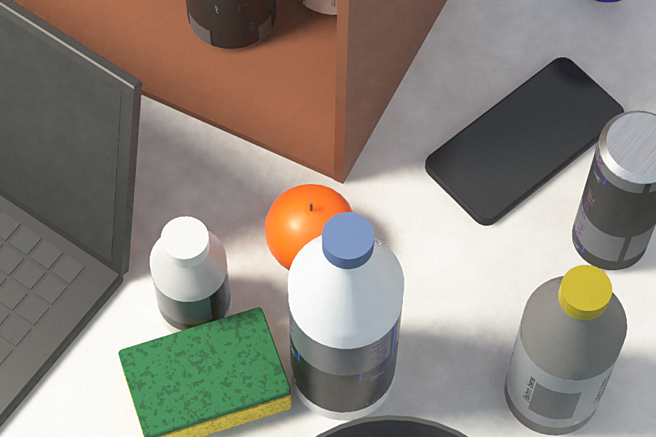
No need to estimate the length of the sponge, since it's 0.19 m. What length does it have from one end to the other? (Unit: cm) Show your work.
Physical size ≈ 19.0 cm (as stated)
There's nothing to calculate: the length is 19.0 cm.
